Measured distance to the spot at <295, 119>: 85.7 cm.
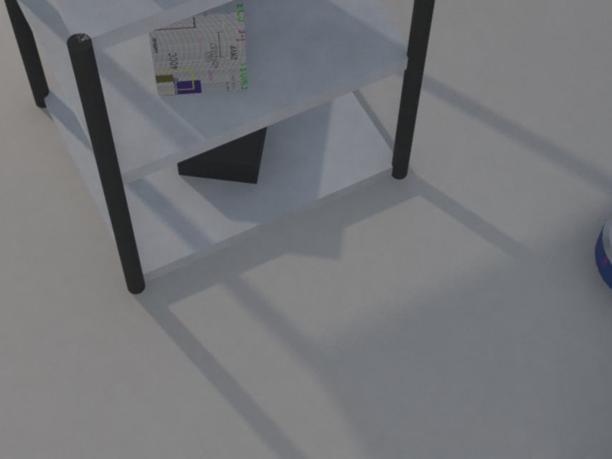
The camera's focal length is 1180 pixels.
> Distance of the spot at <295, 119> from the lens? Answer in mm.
857 mm
